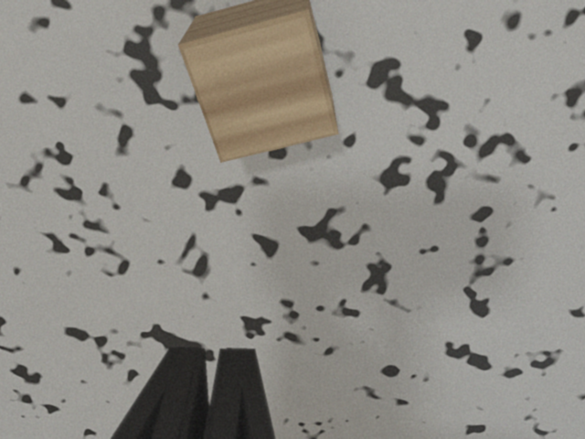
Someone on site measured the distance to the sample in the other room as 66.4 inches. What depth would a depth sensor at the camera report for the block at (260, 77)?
roughly 4.9 inches
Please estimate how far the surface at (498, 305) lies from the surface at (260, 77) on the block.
roughly 4.5 inches
